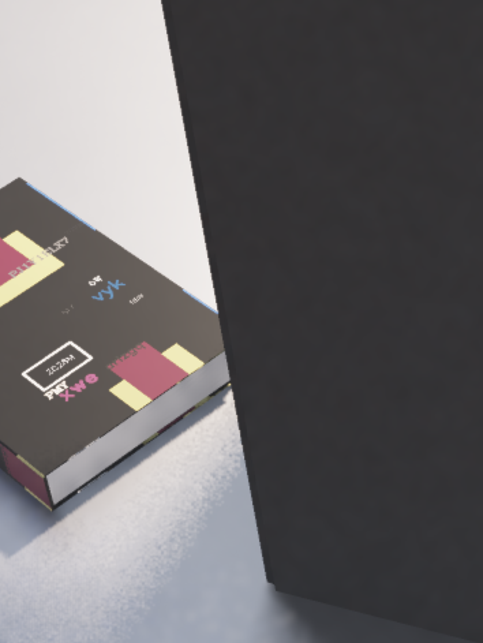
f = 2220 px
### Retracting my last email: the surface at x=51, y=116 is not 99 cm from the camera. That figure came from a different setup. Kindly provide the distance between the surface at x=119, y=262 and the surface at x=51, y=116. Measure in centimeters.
approximately 18 cm

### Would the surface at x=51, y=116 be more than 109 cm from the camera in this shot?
yes

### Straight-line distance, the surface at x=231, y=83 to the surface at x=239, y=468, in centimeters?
approximately 31 cm

